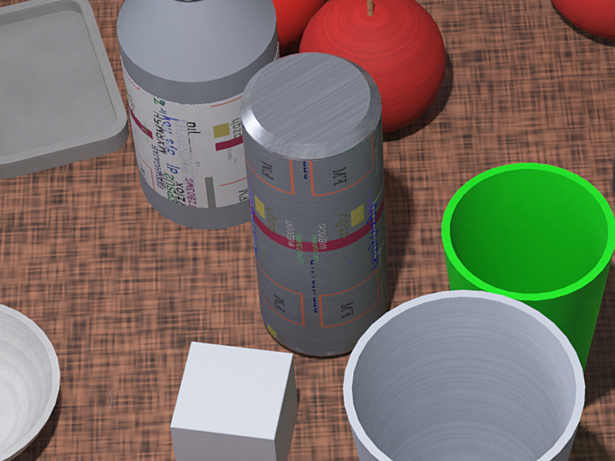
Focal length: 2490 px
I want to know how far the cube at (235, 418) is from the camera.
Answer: It's roughly 0.955 m from the lens.
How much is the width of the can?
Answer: 0.052 m
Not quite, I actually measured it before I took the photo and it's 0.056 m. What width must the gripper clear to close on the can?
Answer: 0.056 m
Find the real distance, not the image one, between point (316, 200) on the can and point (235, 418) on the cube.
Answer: 0.098 m
